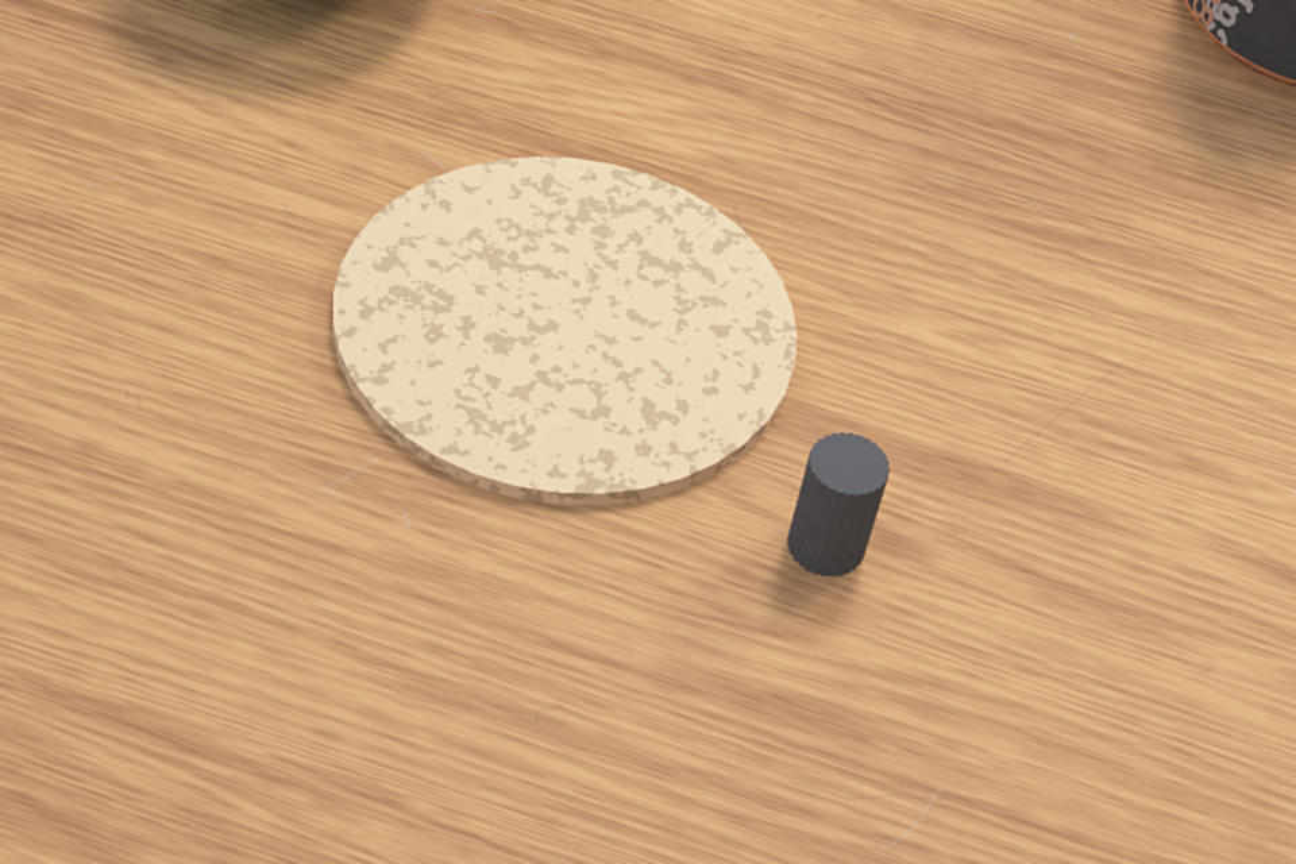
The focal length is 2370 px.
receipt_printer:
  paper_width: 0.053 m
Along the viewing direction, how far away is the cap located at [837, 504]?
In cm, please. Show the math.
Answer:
Actual size ~ 1.7 cm
Opposite edges: (798, 494), (876, 515)
Size in pixels = sqrt((876 - 798)**2 + (515 - 494)**2) = 81 px
Distance from the camera = focal length * actual size / size in pixels = 2370 * 1.7 / 81 = 49.7 cm
